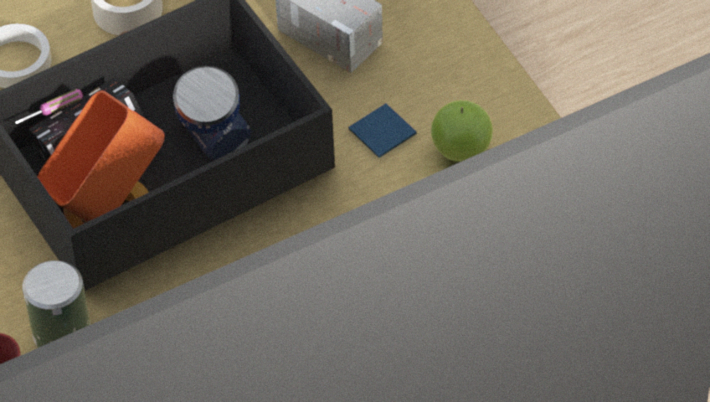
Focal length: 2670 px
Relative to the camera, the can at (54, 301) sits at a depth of 3.27 m.
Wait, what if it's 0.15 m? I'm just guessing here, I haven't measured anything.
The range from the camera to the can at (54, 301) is 3.27 m.
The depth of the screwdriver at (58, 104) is 3.48 m.
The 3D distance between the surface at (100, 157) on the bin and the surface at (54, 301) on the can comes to 0.2 m.
